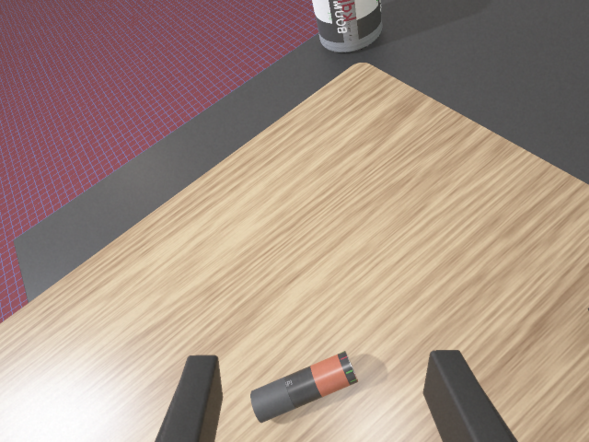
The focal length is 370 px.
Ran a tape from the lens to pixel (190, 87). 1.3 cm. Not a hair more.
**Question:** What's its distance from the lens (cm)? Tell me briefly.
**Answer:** That 1.3 cm doesn't fit this picture. I'd estimate 177.6 cm.

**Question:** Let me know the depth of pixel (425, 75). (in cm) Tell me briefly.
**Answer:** I'd estimate 38.5 cm.

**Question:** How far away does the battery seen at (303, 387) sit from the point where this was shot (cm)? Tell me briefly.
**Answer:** 24.1 cm or so.

